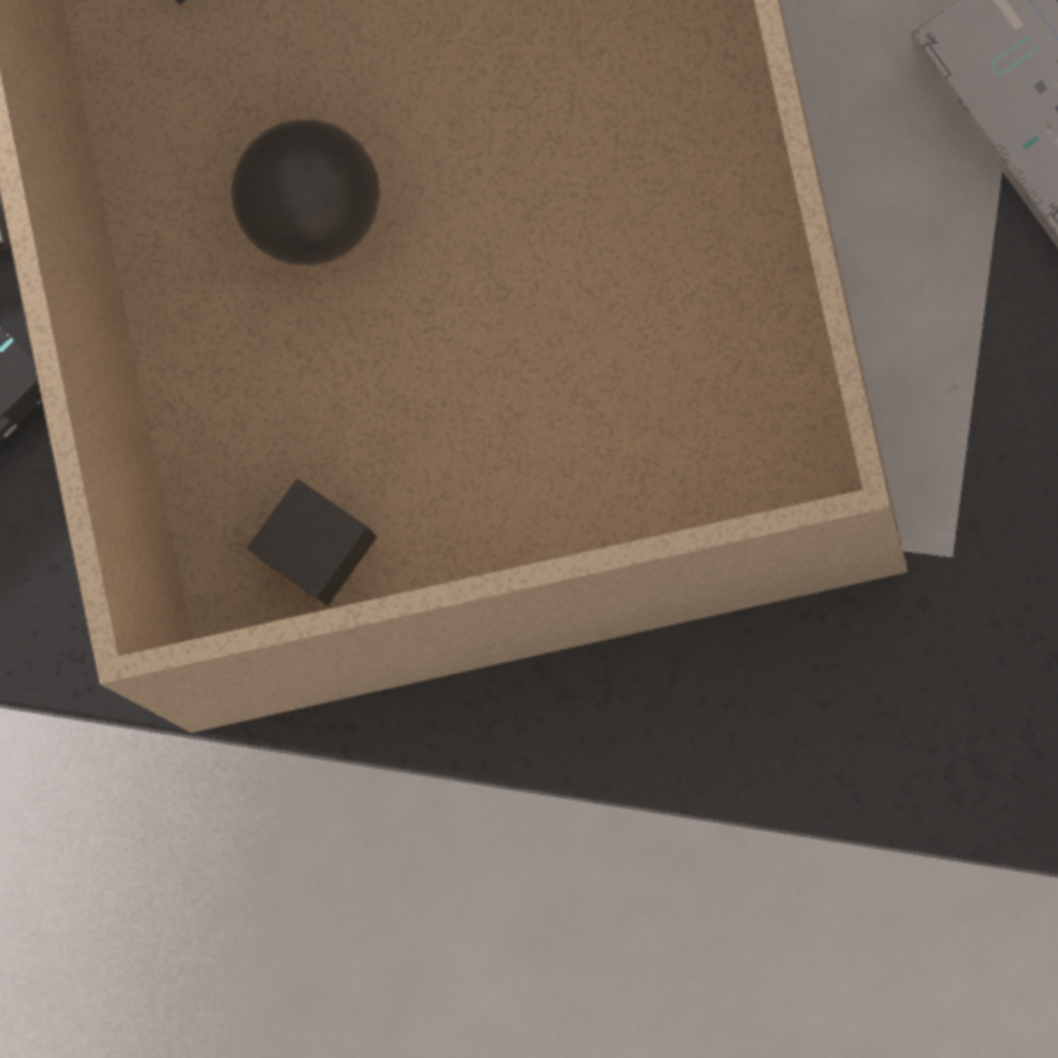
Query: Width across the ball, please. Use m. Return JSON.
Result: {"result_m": 0.06}
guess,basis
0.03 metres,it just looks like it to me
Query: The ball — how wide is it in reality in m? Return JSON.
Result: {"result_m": 0.06}
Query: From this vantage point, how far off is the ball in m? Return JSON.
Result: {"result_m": 2.31}
